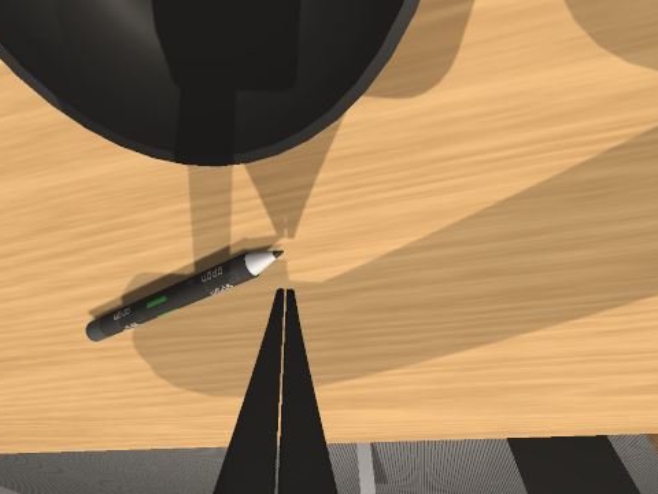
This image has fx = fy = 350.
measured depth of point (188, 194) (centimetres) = 13
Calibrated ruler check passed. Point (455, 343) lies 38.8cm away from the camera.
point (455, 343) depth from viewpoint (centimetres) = 38.8
